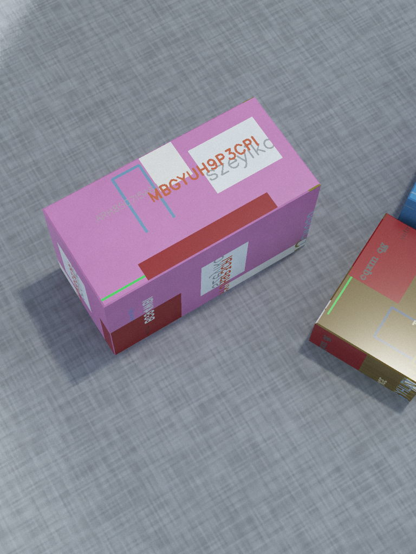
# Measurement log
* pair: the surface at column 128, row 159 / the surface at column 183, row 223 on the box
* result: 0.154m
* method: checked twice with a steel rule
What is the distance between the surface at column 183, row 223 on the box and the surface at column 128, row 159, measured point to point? 0.154m
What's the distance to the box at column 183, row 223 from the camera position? 0.642m
